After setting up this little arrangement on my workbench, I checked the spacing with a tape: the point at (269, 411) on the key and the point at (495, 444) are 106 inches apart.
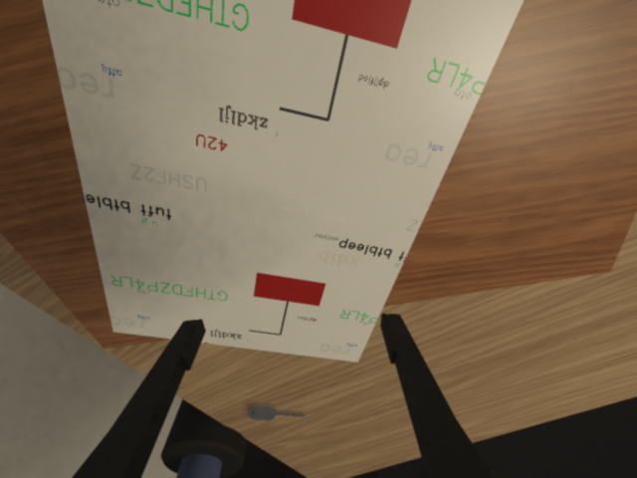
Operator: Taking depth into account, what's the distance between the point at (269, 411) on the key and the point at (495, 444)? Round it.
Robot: 106 inches
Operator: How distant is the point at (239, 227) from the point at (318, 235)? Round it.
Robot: 2 inches
